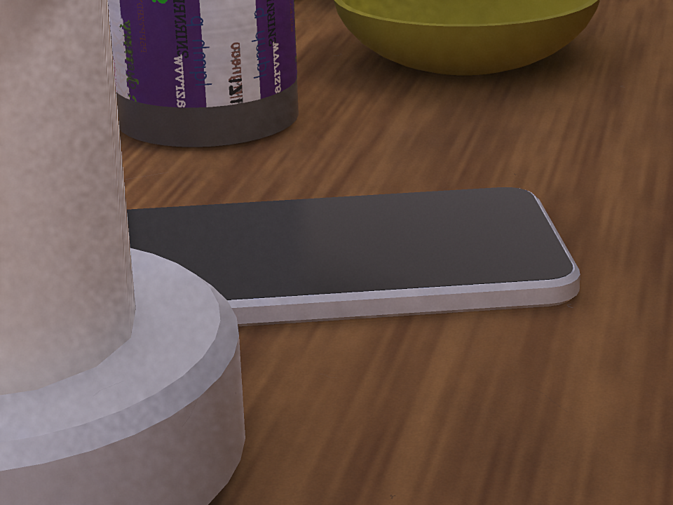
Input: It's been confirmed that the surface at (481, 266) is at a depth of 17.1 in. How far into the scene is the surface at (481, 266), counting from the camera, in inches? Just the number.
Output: 17.1
